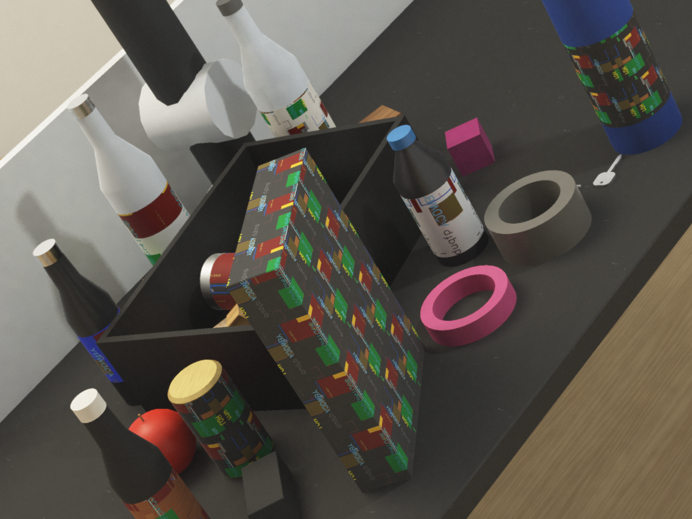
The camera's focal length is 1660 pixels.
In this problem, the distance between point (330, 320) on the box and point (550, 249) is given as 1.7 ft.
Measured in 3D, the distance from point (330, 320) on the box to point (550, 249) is 1.7 ft.
